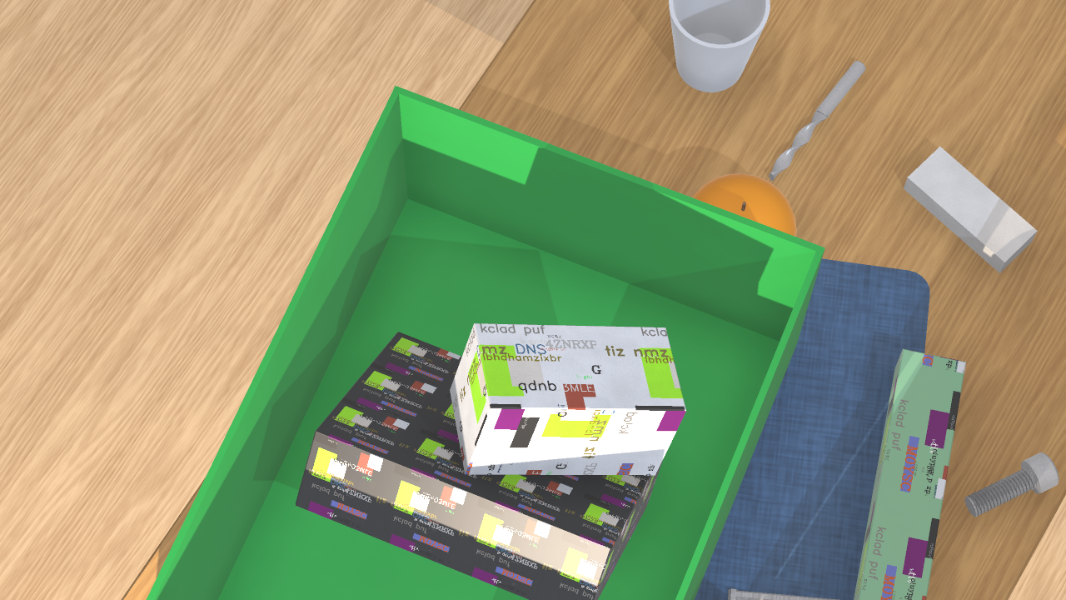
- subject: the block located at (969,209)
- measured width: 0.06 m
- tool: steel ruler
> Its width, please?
0.06 m
